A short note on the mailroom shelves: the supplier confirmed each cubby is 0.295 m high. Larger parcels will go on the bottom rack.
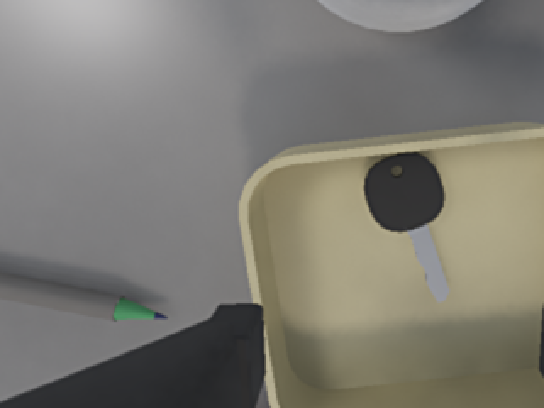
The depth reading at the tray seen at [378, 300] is 0.164 m.
